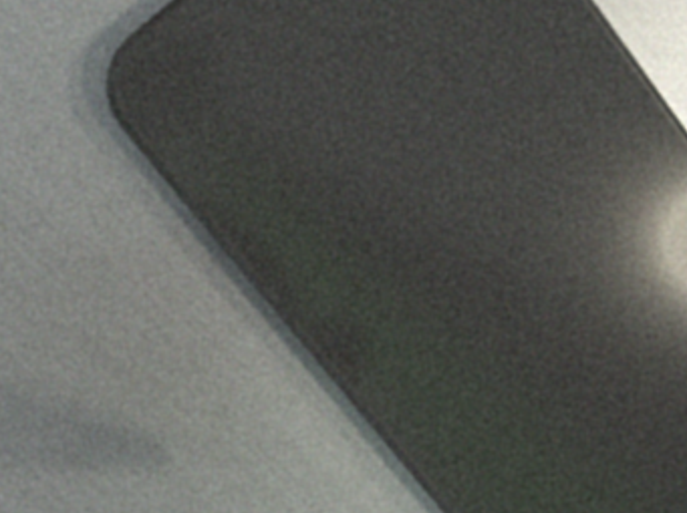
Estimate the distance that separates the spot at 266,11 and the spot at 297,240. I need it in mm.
36
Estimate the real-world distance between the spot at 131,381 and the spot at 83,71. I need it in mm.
51
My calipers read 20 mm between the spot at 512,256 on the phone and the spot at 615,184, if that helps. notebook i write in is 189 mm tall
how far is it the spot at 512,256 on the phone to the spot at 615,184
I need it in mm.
20
